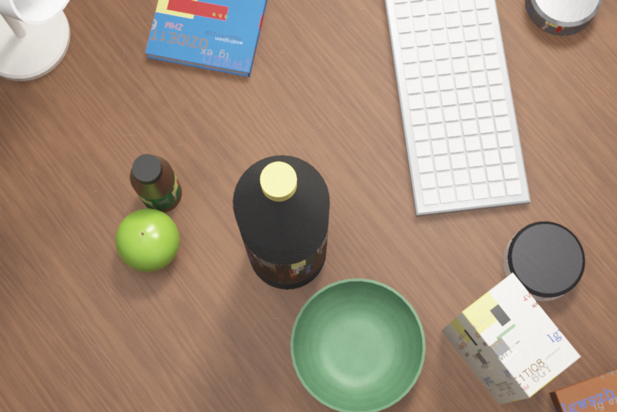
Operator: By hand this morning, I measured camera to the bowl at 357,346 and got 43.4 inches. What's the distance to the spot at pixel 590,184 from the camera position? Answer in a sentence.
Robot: The camera is 45.2 inches from the spot at pixel 590,184.
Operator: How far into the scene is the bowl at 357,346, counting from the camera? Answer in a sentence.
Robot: The stated value is 43.4 inches.
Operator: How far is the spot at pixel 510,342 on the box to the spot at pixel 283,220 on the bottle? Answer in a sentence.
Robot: It comes to 10.1 inches.
